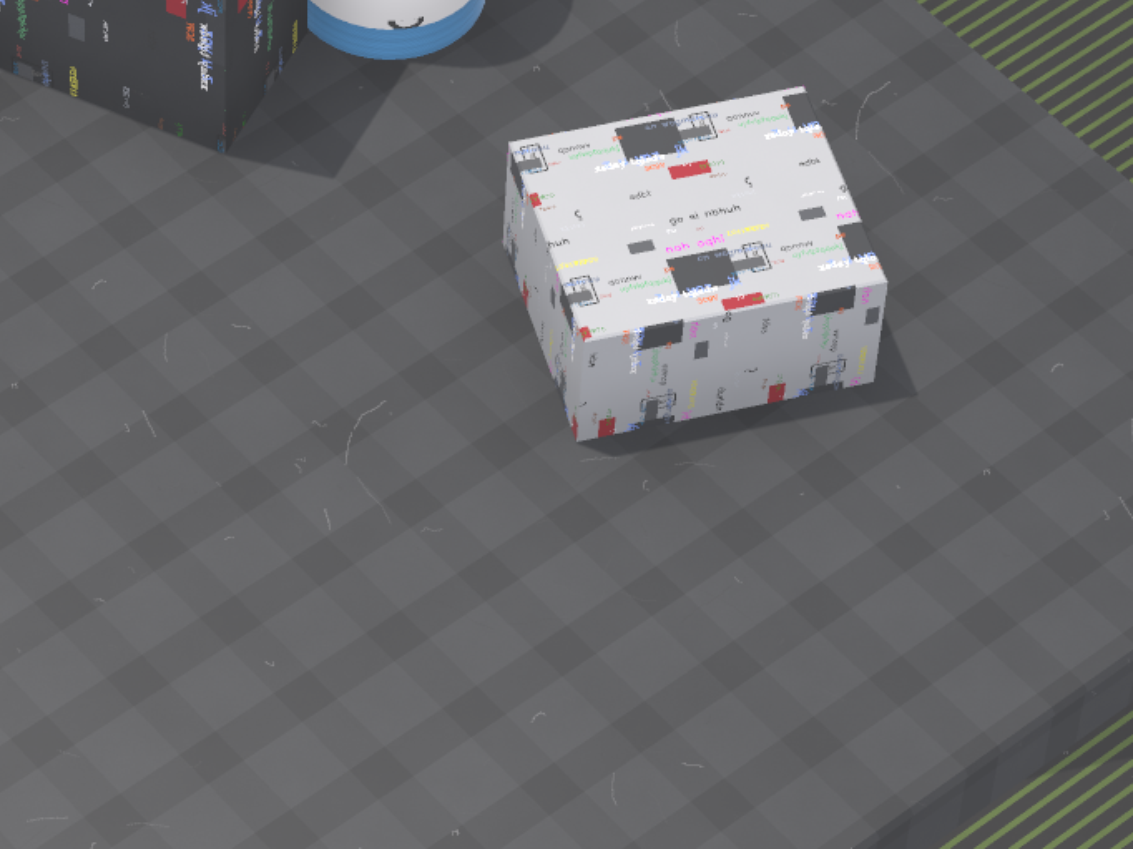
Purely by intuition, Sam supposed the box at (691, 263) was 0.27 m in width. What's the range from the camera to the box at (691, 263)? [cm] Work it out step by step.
Physical size ≈ 11.2 cm
Edges: (524, 295), (864, 227)
Size in pixels = √((864 − 524)² + (295 − 227)²) = 347 px
Focal length ≈ 5480 px
Distance = focal length × physical size / size in pixels = 5480 × 11.2 / 347 = 176.9 cm
